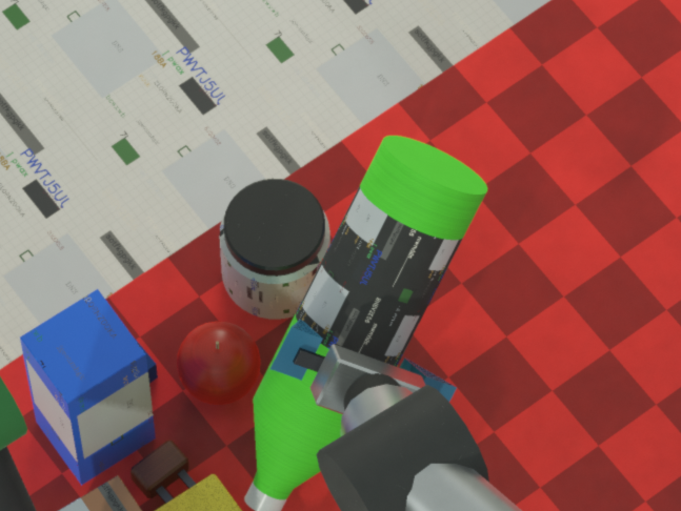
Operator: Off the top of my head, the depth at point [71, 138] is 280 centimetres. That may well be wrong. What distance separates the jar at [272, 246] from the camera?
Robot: 274 centimetres.
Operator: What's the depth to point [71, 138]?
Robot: 358 centimetres.
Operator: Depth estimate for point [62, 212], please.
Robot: 355 centimetres.
